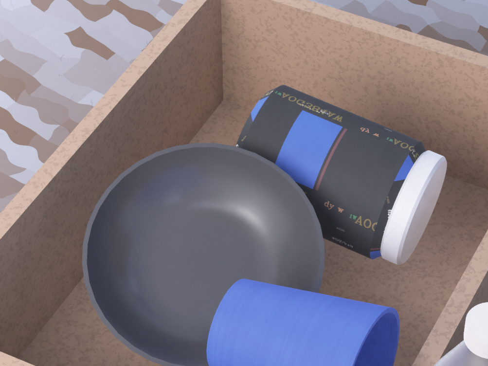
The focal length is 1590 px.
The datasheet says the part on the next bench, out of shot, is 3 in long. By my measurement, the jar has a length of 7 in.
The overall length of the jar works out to 7 in.
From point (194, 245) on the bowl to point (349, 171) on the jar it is 6 in.
